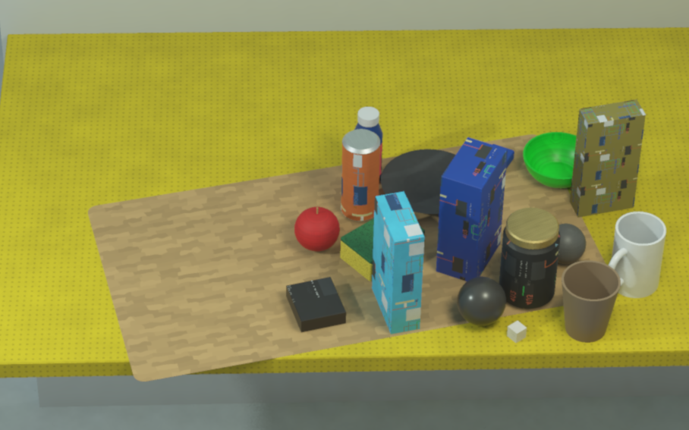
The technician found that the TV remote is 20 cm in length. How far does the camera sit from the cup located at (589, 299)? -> Approx. 319 cm.
